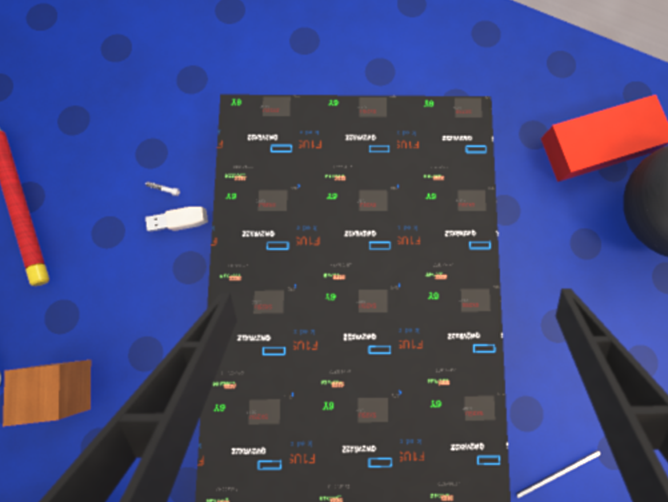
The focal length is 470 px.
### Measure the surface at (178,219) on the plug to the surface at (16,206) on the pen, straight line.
0.094 m

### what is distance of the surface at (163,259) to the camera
0.299 m

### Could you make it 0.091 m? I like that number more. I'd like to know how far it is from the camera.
0.299 m

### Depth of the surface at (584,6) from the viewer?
0.619 m

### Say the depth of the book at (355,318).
0.264 m

